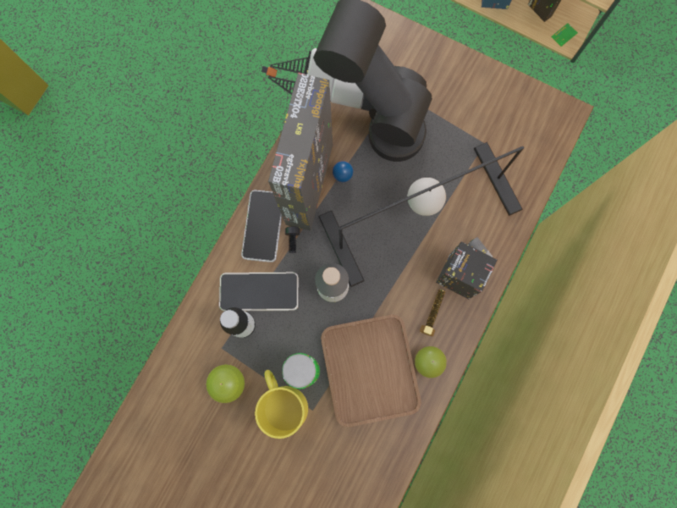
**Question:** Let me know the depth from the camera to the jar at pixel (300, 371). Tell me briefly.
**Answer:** The jar at pixel (300, 371) sits about 1.045 m away.

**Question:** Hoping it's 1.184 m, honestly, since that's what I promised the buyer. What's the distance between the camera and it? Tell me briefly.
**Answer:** 1.045 m, roughly.

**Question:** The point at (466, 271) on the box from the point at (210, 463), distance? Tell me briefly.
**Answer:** My estimate is 0.605 m.

